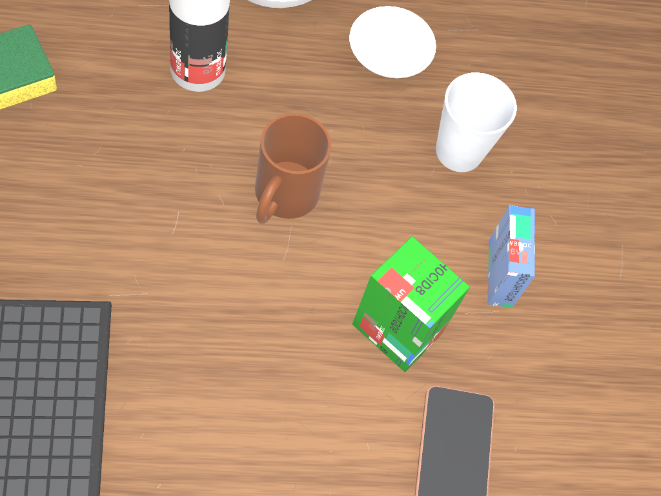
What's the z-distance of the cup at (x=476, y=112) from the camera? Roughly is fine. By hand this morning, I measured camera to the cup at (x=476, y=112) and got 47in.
47in.
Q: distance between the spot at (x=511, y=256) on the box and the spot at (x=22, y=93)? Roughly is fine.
About 22in.
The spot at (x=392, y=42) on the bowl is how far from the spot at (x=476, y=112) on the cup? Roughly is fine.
About 6in.
